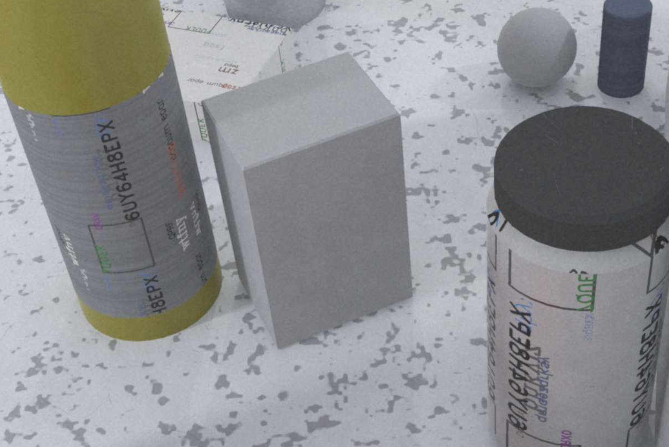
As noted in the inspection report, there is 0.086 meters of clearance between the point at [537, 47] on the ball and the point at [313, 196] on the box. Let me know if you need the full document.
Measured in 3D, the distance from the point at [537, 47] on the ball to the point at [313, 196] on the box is 0.086 meters.
